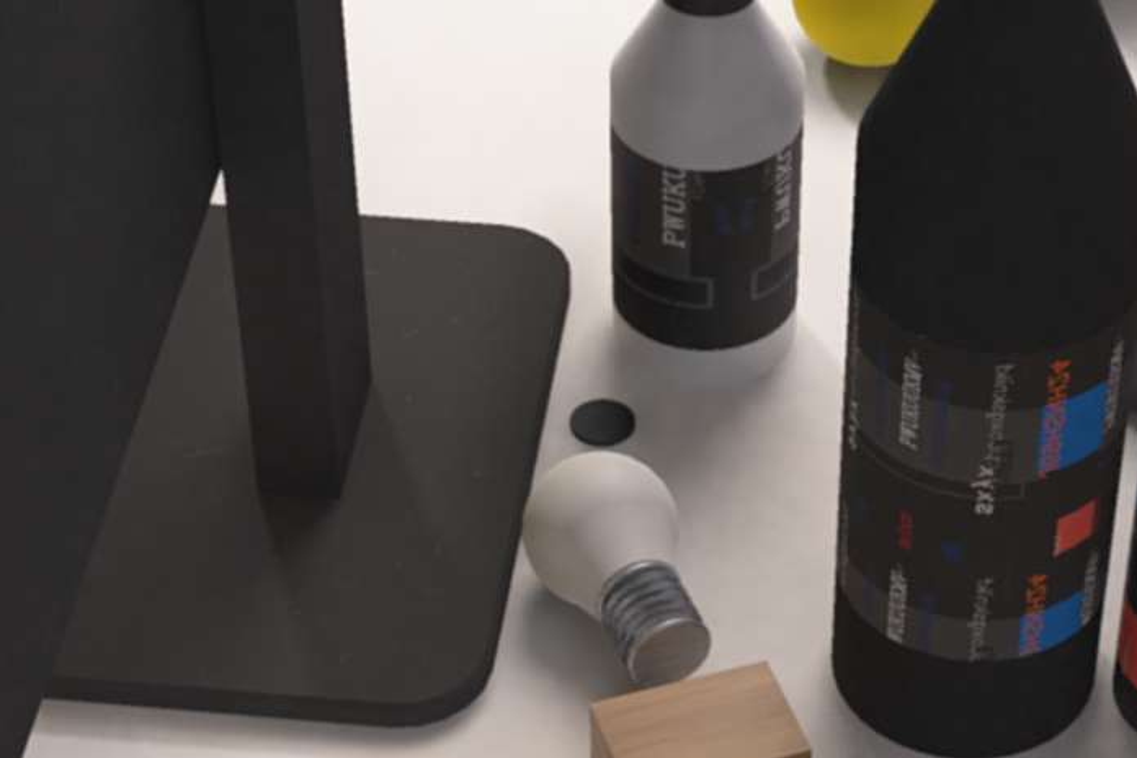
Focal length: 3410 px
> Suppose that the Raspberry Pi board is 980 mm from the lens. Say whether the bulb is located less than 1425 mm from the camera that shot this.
yes
